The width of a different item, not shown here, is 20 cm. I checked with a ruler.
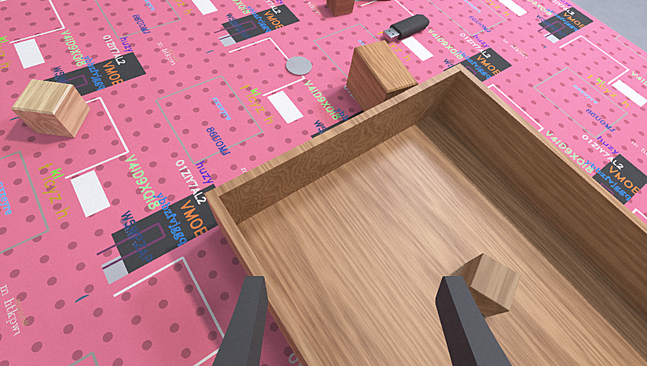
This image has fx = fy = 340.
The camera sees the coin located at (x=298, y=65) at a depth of 31 cm.
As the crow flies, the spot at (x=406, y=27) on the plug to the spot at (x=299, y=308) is 28 cm.
